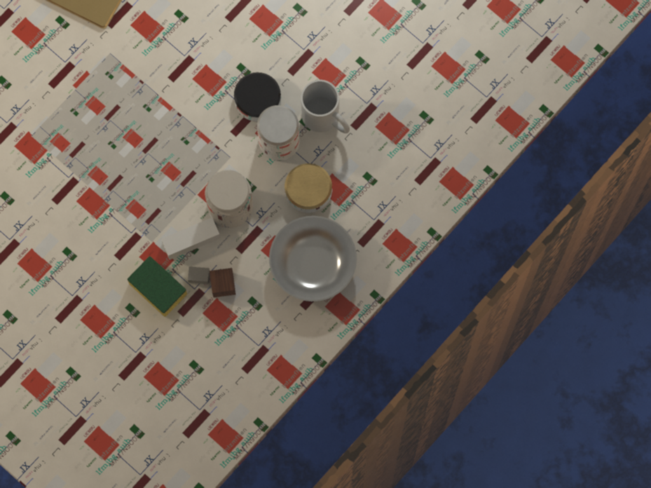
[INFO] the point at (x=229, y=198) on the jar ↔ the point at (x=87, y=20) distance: 0.46m.
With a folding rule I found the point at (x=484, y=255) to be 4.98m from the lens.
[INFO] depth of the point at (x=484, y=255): 4.98m.
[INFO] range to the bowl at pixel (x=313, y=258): 4.16m.
